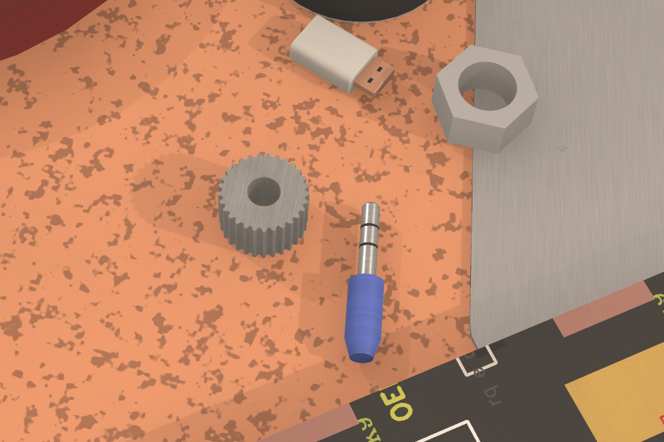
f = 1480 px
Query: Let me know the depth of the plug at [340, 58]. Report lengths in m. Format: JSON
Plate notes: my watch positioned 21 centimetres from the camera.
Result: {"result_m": 0.538}
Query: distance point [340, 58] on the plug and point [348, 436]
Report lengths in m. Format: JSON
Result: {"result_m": 0.151}
